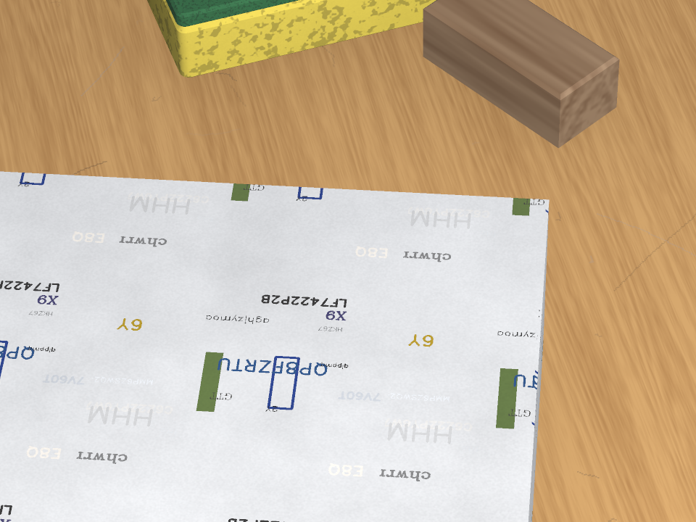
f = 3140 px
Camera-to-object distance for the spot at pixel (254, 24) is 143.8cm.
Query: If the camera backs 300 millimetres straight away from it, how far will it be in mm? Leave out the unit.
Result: 1738
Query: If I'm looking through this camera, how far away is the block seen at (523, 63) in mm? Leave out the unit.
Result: 1406
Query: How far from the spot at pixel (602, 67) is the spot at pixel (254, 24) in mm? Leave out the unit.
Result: 162
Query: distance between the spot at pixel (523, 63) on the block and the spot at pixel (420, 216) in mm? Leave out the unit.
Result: 172
